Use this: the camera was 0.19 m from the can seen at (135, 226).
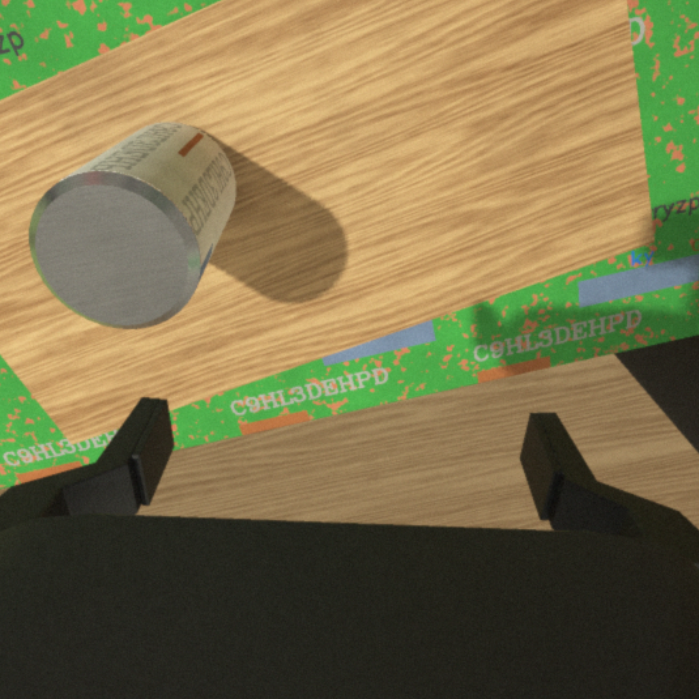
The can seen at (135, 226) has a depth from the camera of 0.19 m.
